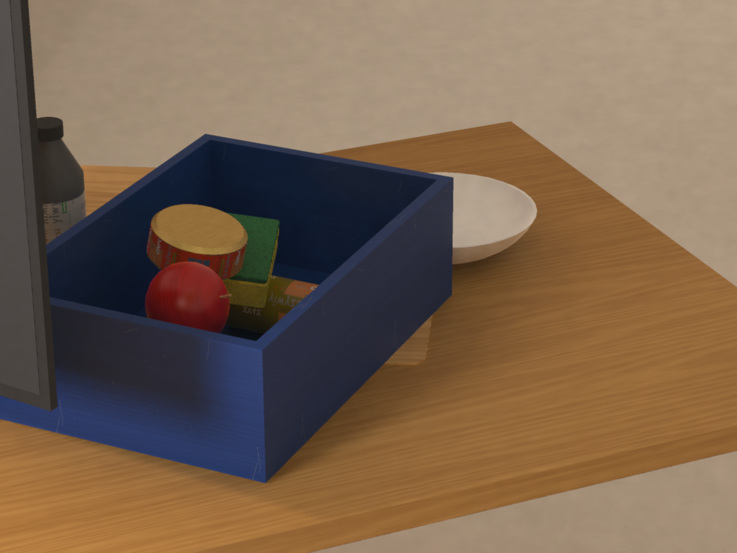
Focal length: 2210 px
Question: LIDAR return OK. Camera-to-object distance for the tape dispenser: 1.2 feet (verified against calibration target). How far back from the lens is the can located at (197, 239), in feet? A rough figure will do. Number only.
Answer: 6

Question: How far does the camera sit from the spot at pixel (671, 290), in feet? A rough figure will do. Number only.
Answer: 7

